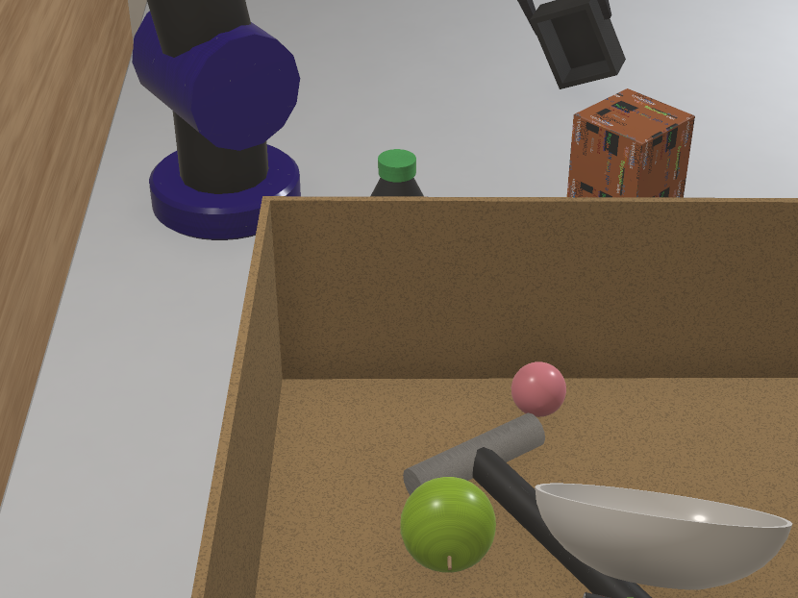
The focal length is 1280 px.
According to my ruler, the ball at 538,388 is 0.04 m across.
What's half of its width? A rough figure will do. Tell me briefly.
That comes to 0.02 m.
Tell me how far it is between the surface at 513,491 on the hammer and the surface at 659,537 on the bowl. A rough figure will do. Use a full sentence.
The segment joining the surface at 513,491 on the hammer and the surface at 659,537 on the bowl has a length of 0.17 m.
